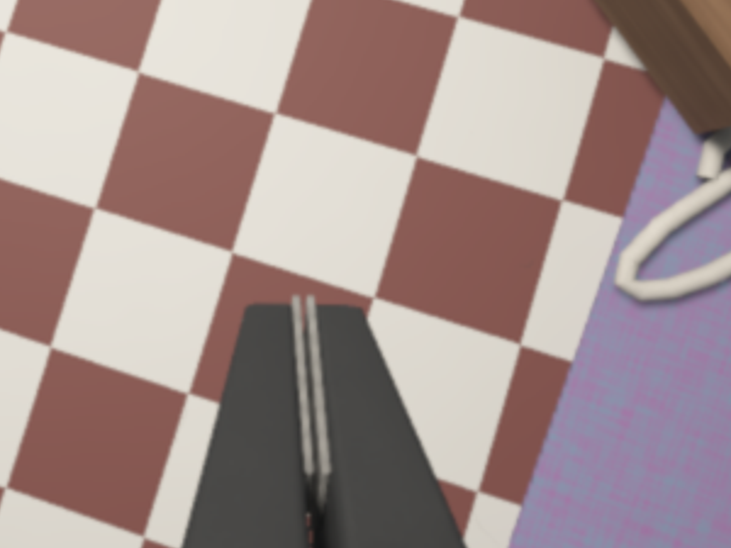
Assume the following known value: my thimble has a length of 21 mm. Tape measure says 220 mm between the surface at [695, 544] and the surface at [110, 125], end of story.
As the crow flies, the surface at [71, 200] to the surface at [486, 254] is 134 mm.
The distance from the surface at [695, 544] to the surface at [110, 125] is 220 mm.
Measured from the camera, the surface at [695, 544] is 364 mm away.
